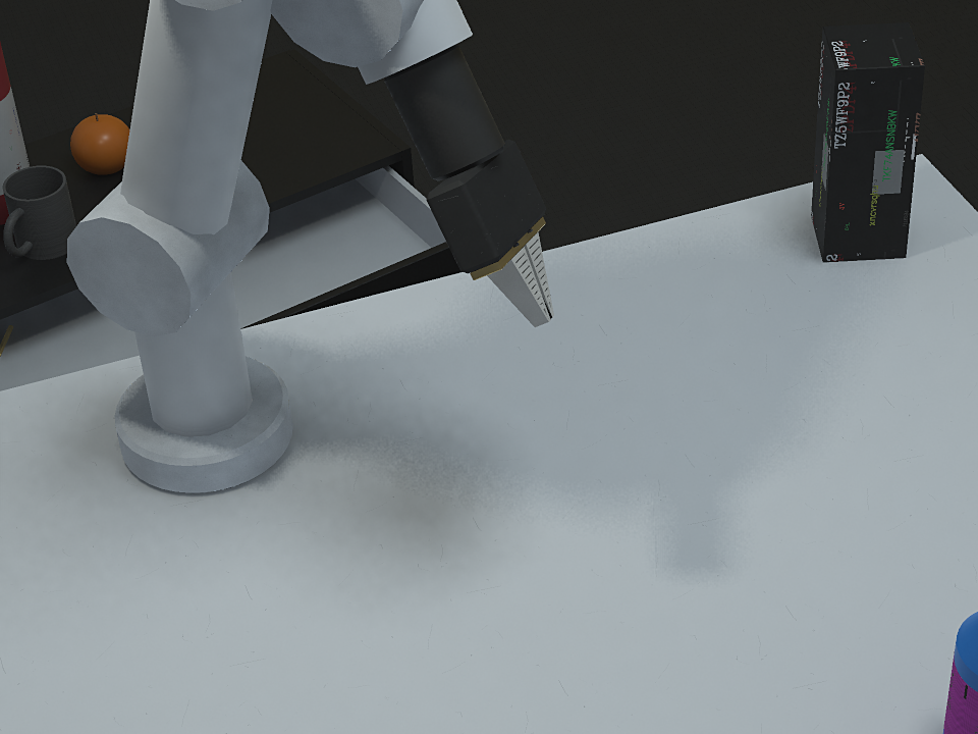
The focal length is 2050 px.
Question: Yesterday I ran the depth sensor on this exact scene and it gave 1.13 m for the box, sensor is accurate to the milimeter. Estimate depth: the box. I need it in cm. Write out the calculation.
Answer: Distance from the camera = 113.0 cm (given)
There's nothing to calculate: the depth is 113.0 cm.
